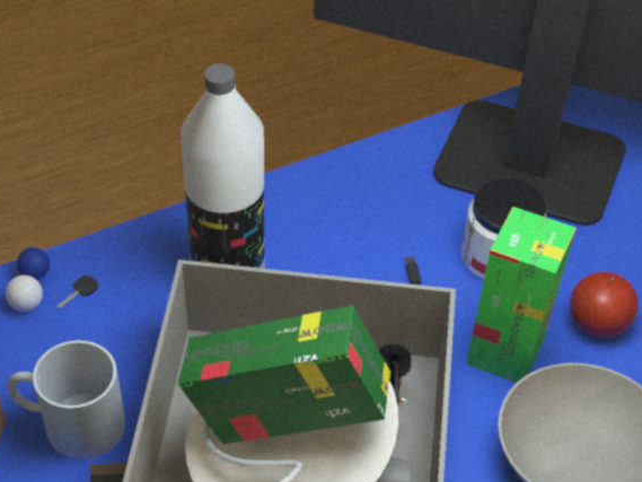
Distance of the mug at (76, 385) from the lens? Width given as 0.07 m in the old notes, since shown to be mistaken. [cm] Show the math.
Actual span ≈ 9.4 cm
Edge pixels: (44, 424), (117, 374)
Apparent span = sqrt((117 - 44)^2 + (424 - 374)^2) = 88 px
Focal length ≈ 1210 px
Distance = focal length * actual span / apparent span = 1210 * 9.4 / 88 = 129.2 cm
